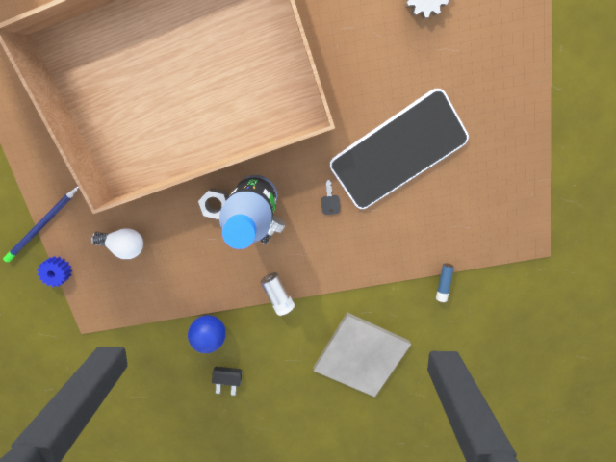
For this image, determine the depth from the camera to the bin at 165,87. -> The bin at 165,87 sits 47.1 cm from the camera.
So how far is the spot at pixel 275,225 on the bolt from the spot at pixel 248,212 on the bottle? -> From the spot at pixel 275,225 on the bolt to the spot at pixel 248,212 on the bottle it is 10.6 cm.
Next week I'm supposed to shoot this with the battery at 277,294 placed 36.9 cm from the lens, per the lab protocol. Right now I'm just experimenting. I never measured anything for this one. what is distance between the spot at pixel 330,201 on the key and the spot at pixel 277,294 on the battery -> Going straight from the spot at pixel 330,201 on the key to the spot at pixel 277,294 on the battery covers 13.5 cm.
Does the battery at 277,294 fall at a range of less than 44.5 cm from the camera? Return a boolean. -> false
